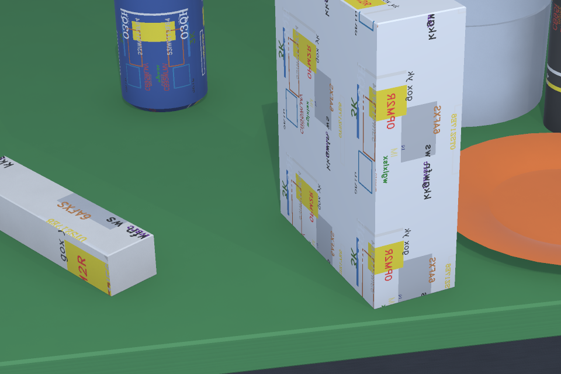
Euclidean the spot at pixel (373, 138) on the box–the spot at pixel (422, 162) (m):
0.044
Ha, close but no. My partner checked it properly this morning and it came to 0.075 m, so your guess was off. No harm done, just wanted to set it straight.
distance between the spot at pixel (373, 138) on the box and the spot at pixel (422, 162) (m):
0.075
